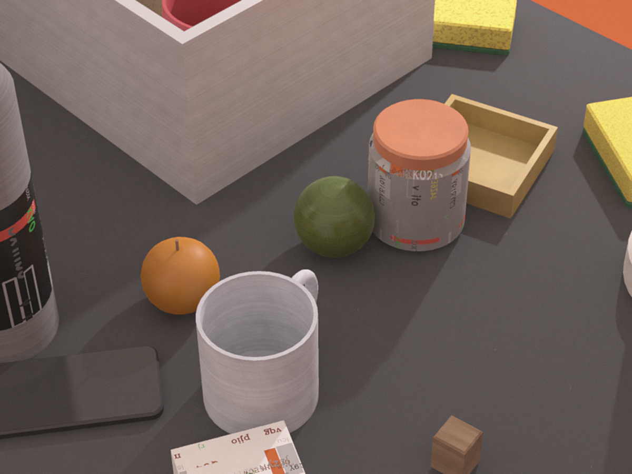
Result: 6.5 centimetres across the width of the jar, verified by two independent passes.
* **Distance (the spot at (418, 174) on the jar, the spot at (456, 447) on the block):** 18.9 centimetres.
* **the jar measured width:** 6.5 centimetres.
